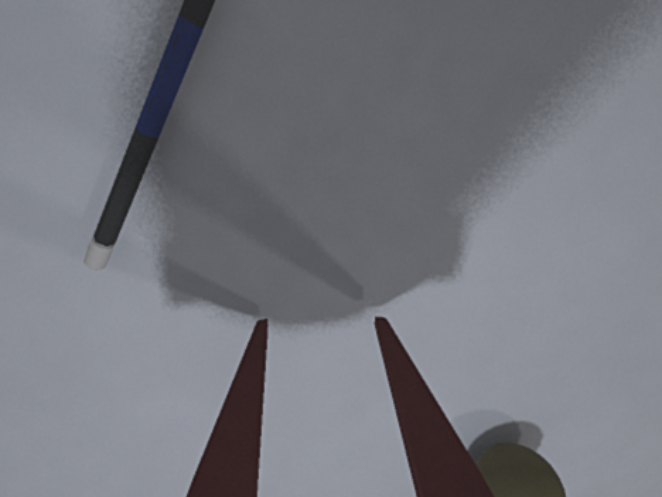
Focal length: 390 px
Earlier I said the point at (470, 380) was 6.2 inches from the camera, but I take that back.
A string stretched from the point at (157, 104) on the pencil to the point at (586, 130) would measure 6 inches.
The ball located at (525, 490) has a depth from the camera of 8.2 inches.
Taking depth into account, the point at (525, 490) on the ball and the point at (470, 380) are 2.2 inches apart.
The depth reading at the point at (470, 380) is 8.3 inches.
